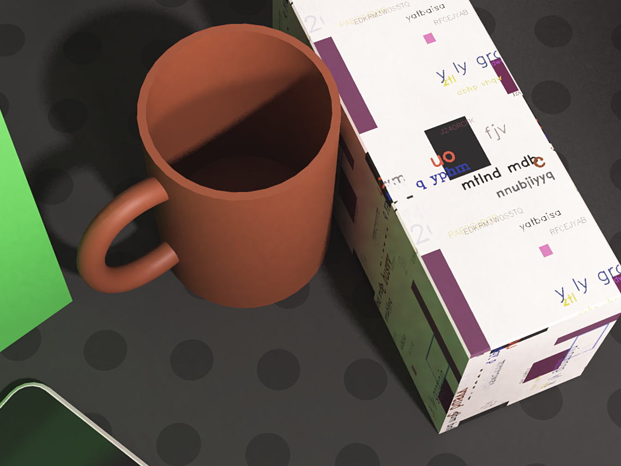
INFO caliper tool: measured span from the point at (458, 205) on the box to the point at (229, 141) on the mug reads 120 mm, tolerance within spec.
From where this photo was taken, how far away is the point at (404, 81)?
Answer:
It's 444 mm away.
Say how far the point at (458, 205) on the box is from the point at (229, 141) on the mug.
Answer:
Straight line: 120 mm.
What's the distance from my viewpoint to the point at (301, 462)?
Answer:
473 mm.
